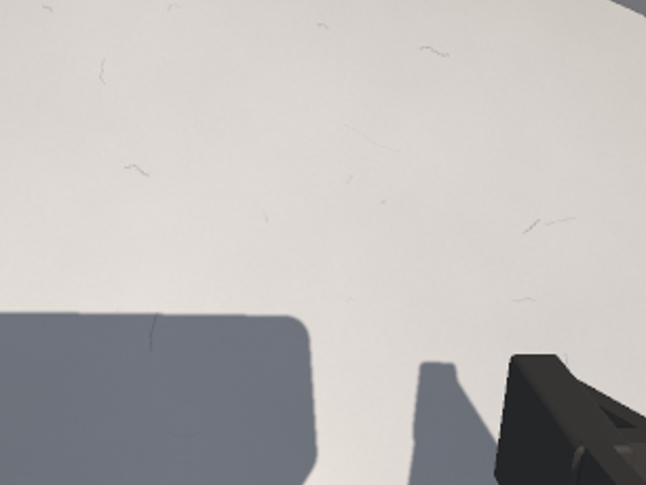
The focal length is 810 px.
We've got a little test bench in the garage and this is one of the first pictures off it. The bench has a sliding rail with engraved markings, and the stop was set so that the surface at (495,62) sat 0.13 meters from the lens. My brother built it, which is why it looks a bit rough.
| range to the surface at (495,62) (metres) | 0.13 |
